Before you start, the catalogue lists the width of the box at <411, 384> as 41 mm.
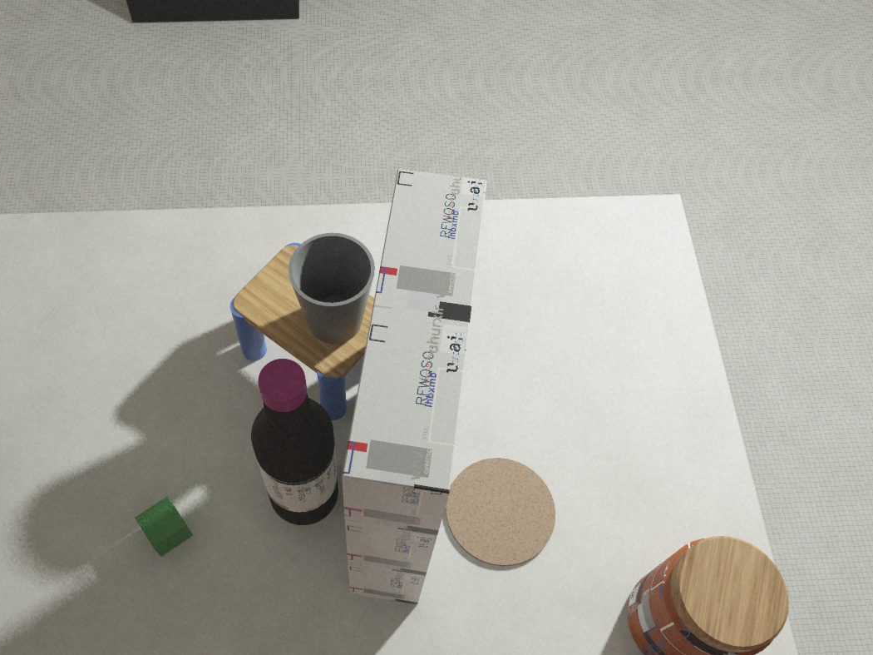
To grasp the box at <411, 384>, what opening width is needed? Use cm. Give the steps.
True span ≈ 4.1 cm (as stated)
So the width is 4.1 cm.
